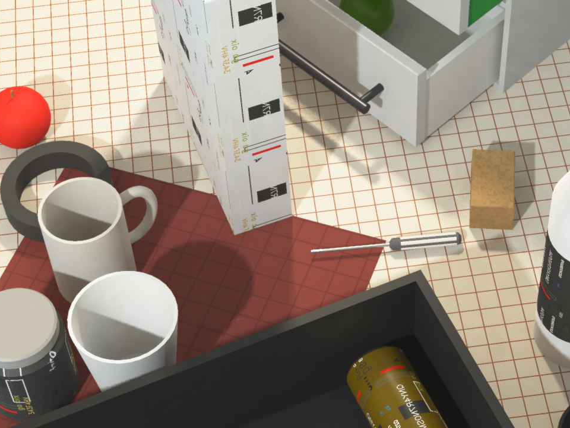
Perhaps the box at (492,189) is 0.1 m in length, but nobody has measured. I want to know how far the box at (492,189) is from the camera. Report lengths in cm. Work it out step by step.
True size ≈ 7.4 cm
Opposite edges: (491, 228), (493, 150)
Size in the image = √((493 - 491)² + (228 - 150)²) = 78 px
Focal length ≈ 1530 px
Depth = focal length × true size / size in the image = 1530 × 7.4 / 78 = 145.2 cm
